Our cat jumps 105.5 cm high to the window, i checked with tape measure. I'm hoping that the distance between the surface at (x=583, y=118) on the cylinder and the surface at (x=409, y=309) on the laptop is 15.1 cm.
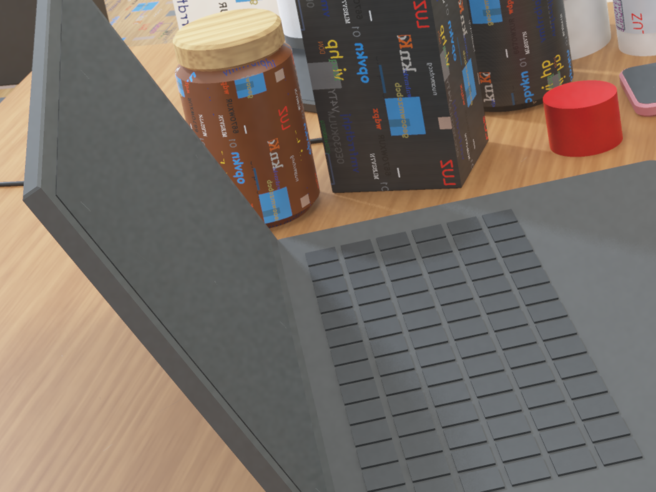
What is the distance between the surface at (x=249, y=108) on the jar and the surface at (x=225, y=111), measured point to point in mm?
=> 13 millimeters.
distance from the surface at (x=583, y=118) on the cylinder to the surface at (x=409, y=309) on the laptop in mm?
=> 211 millimeters.
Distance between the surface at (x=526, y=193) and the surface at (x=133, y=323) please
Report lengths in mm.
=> 385 millimeters.
